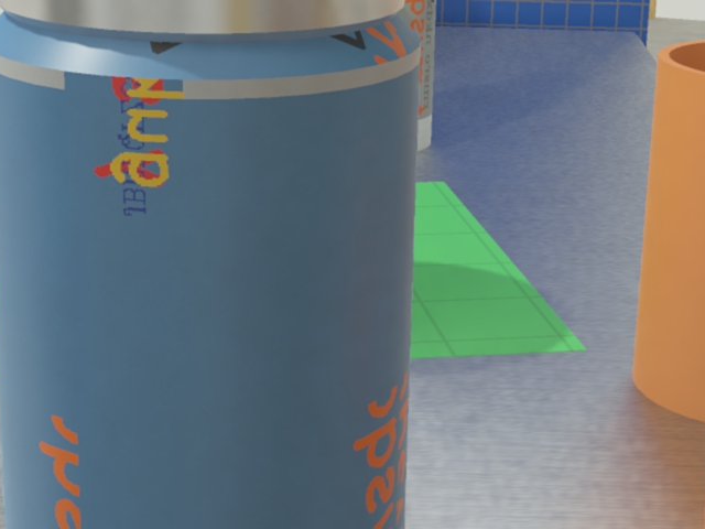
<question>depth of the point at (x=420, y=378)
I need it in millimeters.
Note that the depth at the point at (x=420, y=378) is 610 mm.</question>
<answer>610 mm</answer>
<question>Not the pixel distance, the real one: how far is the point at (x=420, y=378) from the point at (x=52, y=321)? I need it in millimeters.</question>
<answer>roughly 274 mm</answer>
